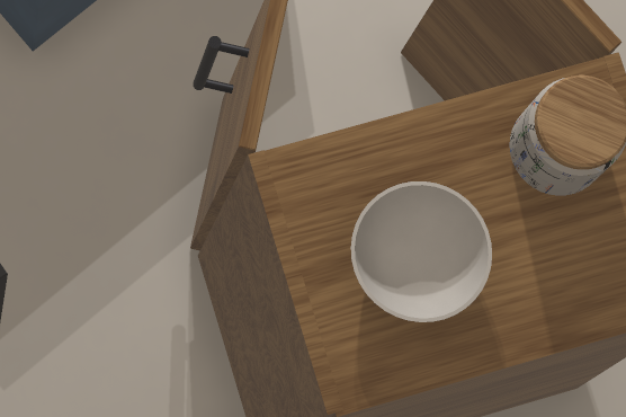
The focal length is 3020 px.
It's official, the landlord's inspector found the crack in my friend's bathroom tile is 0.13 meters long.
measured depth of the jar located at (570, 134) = 2.29 meters
